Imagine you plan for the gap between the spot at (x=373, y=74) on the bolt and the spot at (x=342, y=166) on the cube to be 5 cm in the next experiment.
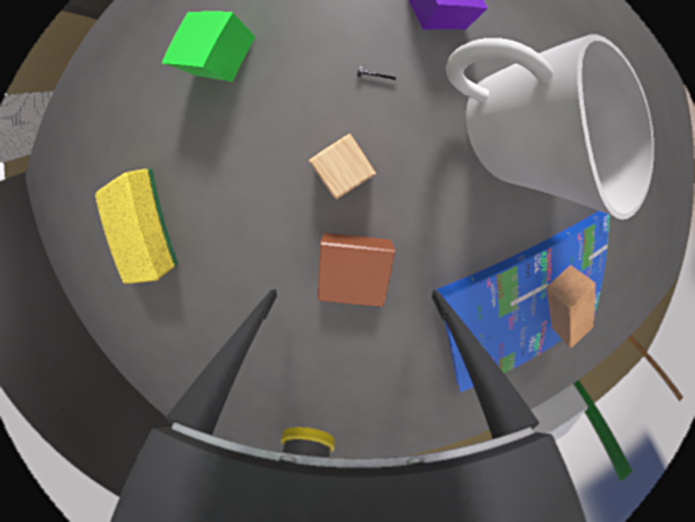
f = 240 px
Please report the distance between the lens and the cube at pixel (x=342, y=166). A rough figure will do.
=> Around 13 cm
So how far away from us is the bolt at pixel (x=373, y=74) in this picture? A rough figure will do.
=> Around 12 cm
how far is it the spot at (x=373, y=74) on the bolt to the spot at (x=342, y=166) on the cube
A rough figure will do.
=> Around 7 cm
